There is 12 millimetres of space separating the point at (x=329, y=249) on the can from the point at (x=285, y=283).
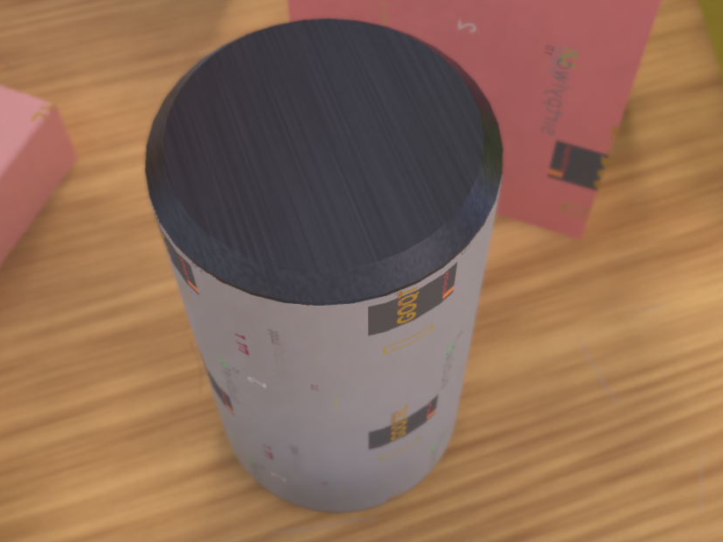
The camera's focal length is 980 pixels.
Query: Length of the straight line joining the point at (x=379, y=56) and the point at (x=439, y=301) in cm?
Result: 6.2 cm
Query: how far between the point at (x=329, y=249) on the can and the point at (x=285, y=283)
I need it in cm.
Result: 1.2 cm
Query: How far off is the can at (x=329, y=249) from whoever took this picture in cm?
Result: 21 cm
